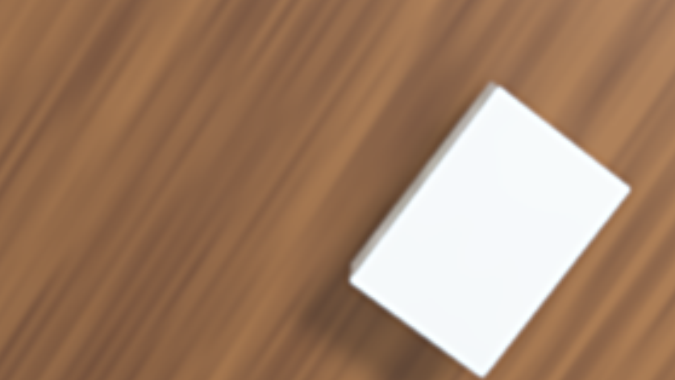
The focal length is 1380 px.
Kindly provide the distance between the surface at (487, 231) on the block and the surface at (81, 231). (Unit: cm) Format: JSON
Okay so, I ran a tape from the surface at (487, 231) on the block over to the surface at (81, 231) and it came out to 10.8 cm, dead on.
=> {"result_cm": 10.8}
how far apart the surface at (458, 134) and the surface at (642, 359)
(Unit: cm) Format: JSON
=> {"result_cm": 8.4}
